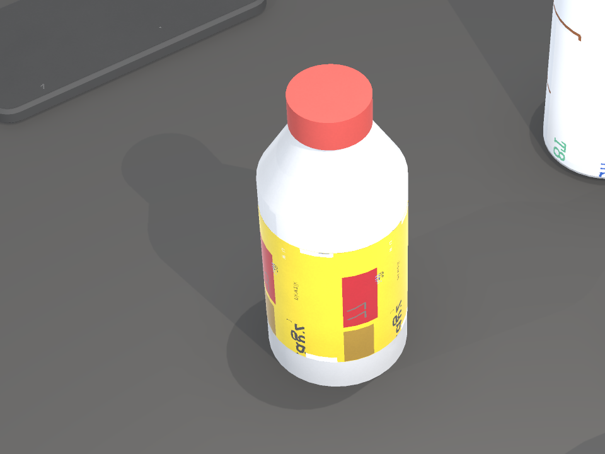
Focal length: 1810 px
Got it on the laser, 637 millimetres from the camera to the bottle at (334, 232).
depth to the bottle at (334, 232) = 637 millimetres
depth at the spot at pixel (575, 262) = 739 millimetres
